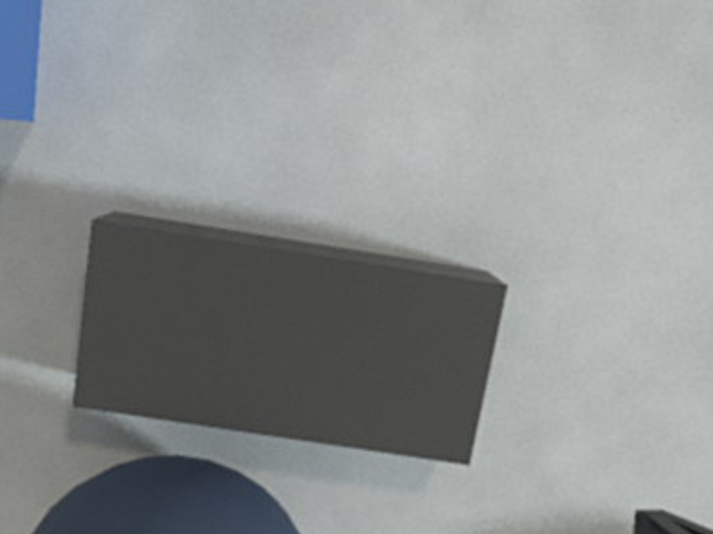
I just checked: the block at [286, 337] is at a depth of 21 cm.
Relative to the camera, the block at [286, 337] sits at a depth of 21 cm.
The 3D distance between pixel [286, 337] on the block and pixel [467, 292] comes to 5 cm.
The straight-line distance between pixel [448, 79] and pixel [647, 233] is 7 cm.
